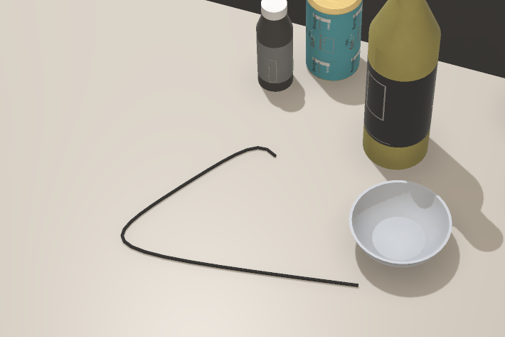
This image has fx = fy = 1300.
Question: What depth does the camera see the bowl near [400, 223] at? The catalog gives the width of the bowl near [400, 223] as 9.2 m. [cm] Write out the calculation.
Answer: 9.2 m can't be right, so I'll go by the picture.
Actual span: about 11.0 cm
Opposite edges: (349, 223), (452, 223)
Span in pixels = 452 - 349 = 103 px
Depth = focal length * actual span / span in pixels = 1300 * 11.0 / 103 = 138.8 cm
